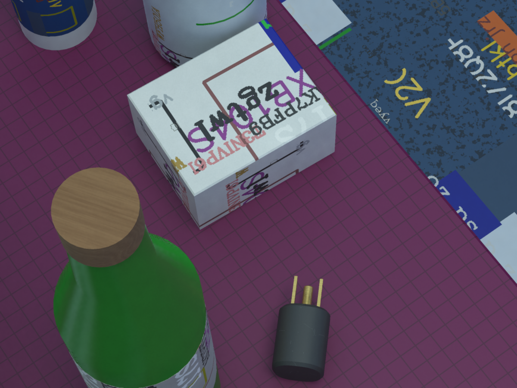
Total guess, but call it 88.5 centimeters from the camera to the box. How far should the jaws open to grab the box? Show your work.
Depth ≈ 68.6 cm
Endpoints: (158, 165), (309, 77)
Size in pixels = √((309 - 158)² + (165 - 77)²) = 175 px
Focal length ≈ 1330 px
Physical size = depth · size in pixels / focal length = 68.6 · 175 / 1330 = 9.0 cm
